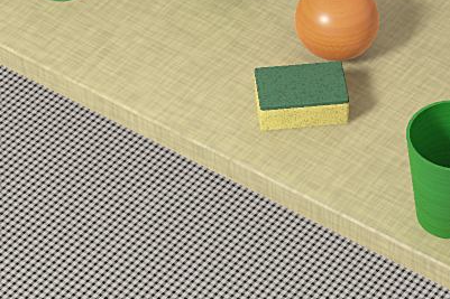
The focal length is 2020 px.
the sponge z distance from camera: 1.93 metres
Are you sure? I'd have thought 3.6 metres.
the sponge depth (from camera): 1.93 metres
